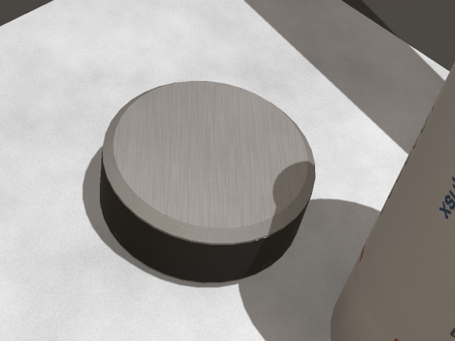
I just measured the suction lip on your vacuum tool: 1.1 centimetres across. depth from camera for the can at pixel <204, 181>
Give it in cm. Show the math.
Physical size ~ 8.1 cm
Edges: (102, 167), (309, 197)
Size in pixels = sqrt((309 - 102)**2 + (197 - 167)**2) = 209 px
Focal length ~ 830 px
Distance = focal length * physical size / size in pixels = 830 * 8.1 / 209 = 32.2 cm
